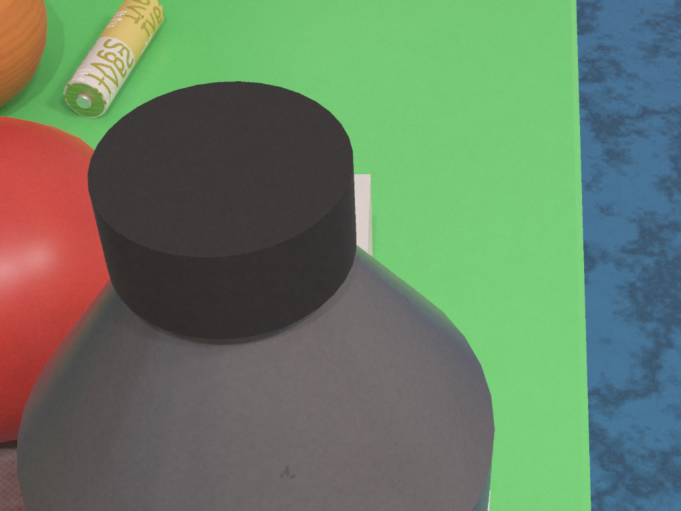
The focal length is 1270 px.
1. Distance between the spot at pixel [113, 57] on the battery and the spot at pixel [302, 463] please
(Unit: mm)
Around 271 millimeters.
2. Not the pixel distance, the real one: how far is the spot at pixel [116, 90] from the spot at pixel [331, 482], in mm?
Around 267 millimeters.
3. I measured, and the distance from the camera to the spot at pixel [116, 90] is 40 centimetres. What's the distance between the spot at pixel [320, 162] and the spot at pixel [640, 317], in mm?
Around 1280 millimeters.
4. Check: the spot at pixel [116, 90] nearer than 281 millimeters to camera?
No.
